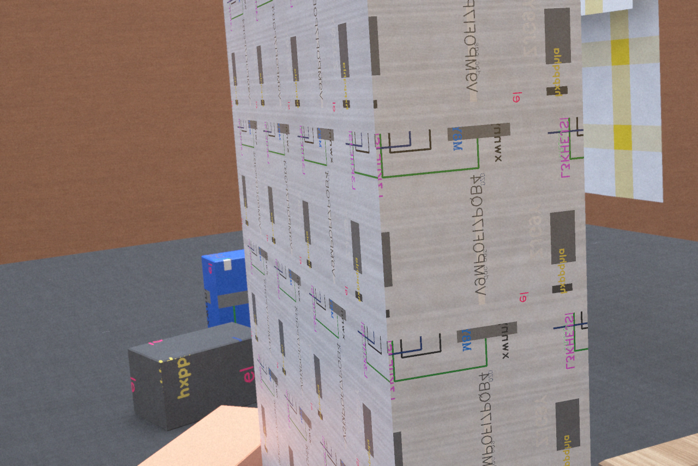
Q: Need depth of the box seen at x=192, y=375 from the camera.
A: approx. 0.544 metres
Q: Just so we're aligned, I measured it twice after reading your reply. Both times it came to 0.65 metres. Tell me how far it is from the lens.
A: 0.65 metres
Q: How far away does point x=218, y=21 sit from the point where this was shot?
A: approx. 4.091 metres
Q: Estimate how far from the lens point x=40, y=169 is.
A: approx. 4.069 metres
